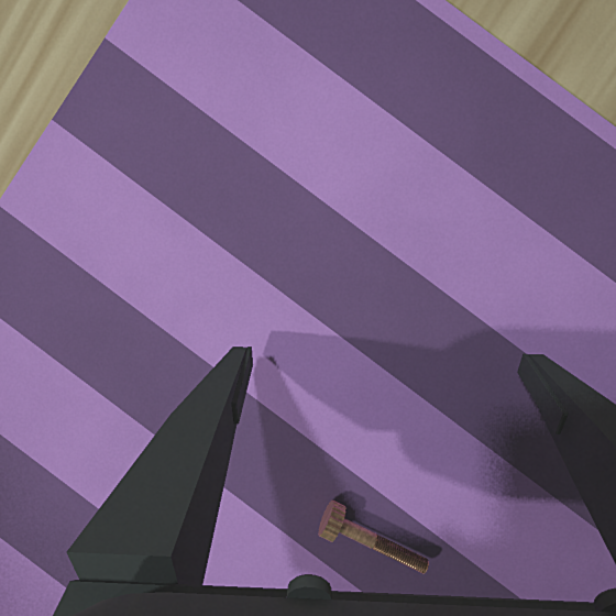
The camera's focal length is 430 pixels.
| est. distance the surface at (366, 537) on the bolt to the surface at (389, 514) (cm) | 1 |
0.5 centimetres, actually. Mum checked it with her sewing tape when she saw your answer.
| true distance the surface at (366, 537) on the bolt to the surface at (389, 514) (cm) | 0.5 |
